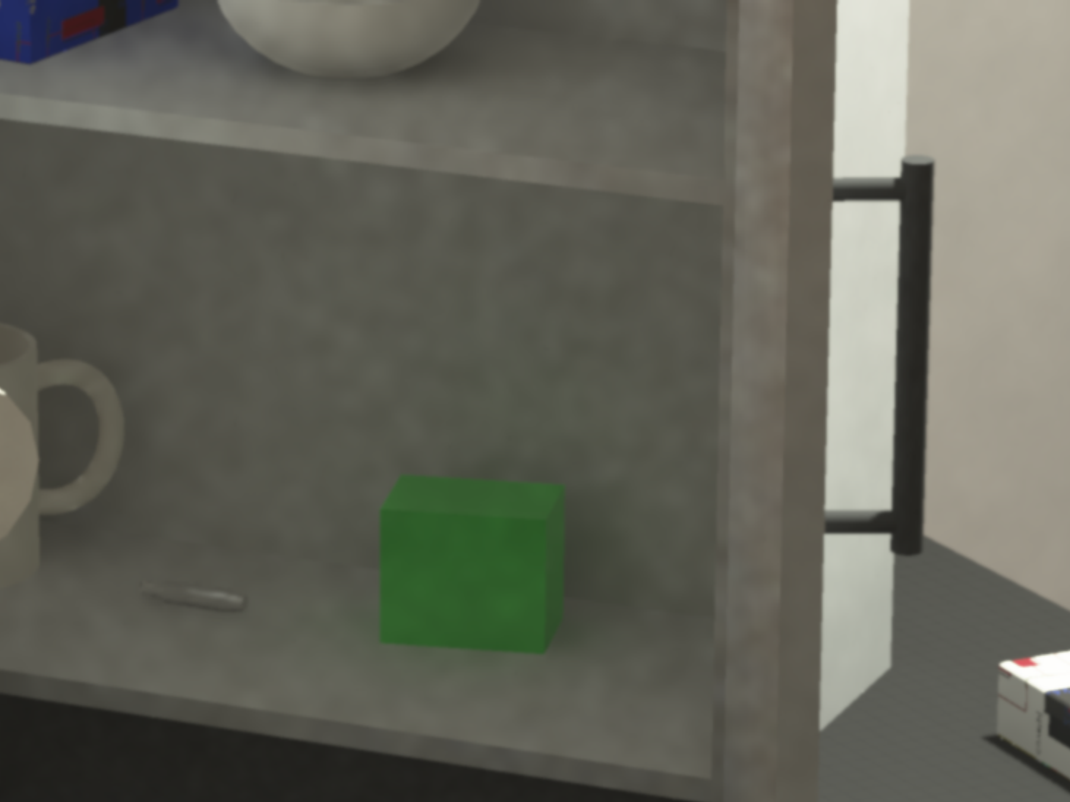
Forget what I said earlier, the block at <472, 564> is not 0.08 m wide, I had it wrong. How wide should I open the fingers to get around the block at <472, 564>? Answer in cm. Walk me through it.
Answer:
Distance from the camera ≈ 276.7 cm
Endpoints: (379, 558), (562, 569)
Apparent size = √((562 − 379)² + (569 − 558)²) = 183 px
Focal length ≈ 7260 px
Actual size = distance from the camera × apparent size / focal length = 276.7 × 183 / 7260 = 7.0 cm
